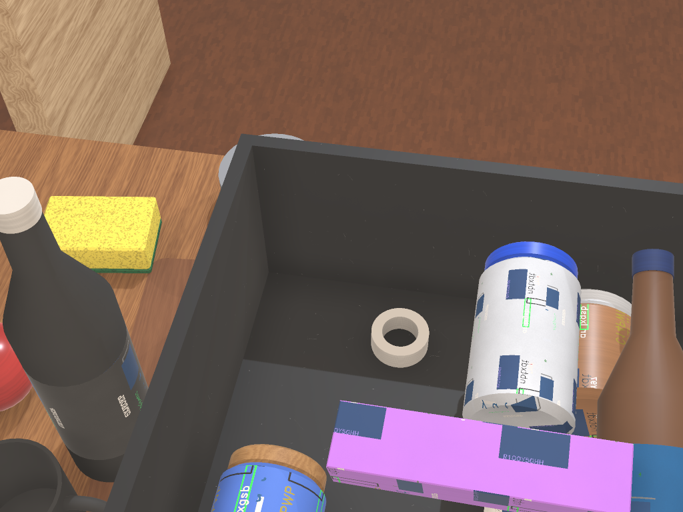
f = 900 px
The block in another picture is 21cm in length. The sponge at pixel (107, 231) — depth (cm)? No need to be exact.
Around 86cm.
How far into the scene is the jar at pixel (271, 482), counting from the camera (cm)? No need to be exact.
Around 64cm.
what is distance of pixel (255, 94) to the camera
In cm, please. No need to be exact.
Around 231cm.
